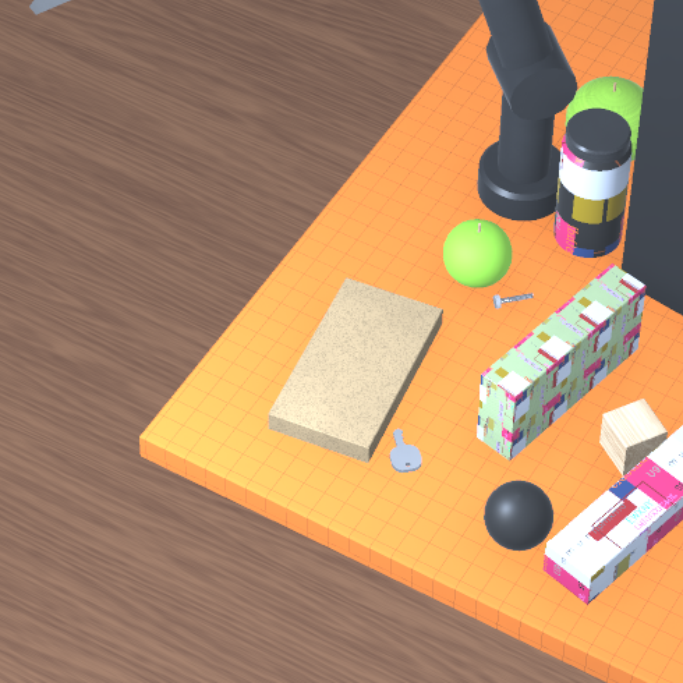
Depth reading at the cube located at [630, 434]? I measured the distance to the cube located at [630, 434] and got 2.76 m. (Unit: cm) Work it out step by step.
Distance from the camera = 276.0 cm, as given
So the depth is 276.0 cm.
